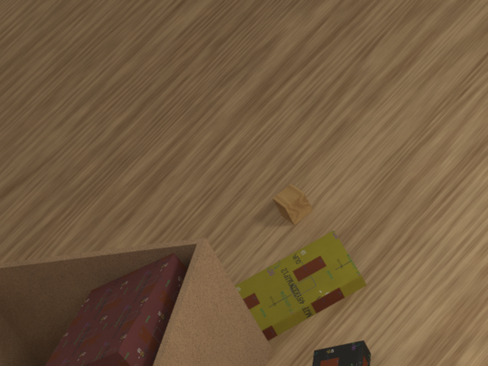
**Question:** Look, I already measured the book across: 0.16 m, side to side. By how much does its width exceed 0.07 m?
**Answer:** 0.09 m

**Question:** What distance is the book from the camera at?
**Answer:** 2.34 m

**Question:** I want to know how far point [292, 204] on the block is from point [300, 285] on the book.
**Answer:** 0.17 m

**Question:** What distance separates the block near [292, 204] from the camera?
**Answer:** 2.46 m

